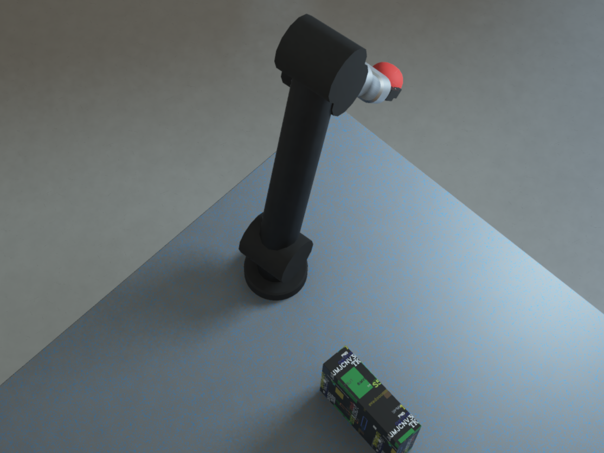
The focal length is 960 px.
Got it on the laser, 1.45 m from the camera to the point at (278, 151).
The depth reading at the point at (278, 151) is 1.45 m.
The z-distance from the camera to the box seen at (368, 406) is 1.49 m.
